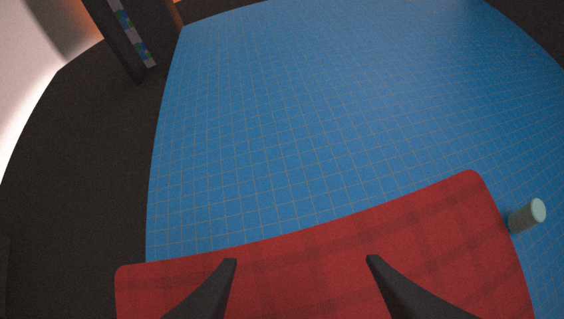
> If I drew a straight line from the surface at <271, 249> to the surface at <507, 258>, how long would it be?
About 25.3 cm
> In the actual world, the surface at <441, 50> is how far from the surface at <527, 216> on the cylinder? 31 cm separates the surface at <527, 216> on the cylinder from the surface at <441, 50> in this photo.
31 cm
